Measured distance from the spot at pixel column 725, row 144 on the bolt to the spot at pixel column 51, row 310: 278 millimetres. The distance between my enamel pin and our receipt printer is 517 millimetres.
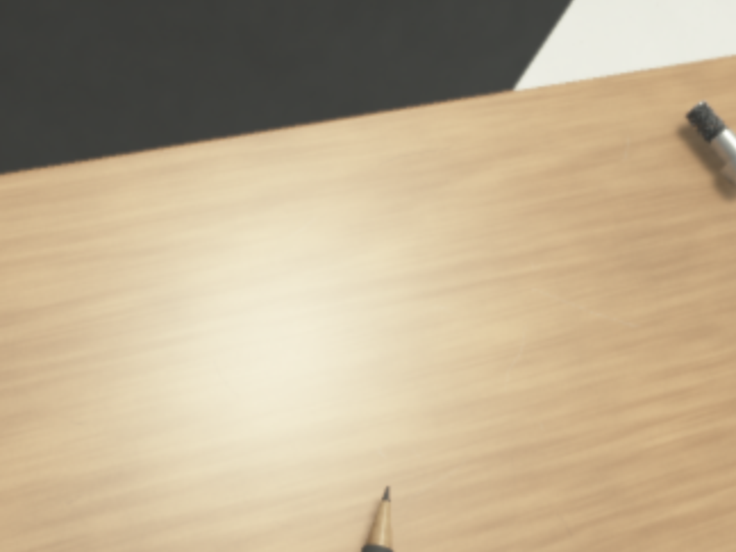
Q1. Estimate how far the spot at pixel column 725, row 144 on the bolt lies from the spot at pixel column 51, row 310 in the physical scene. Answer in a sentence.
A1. The segment joining the spot at pixel column 725, row 144 on the bolt and the spot at pixel column 51, row 310 has a length of 278 millimetres.

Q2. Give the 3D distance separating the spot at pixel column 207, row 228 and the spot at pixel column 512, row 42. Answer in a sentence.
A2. As the crow flies, the spot at pixel column 207, row 228 to the spot at pixel column 512, row 42 is 955 millimetres.

